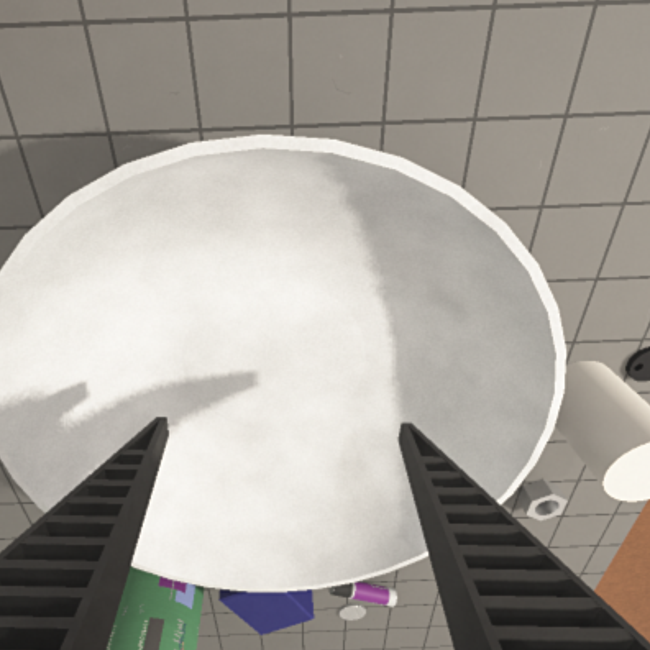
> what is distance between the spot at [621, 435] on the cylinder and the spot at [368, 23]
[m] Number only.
0.17
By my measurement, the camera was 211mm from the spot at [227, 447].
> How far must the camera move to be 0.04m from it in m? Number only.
0.171
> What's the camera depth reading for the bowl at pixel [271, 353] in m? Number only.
0.188
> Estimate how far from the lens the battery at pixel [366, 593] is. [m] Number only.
0.283
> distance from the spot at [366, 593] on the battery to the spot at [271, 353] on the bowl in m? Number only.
0.191
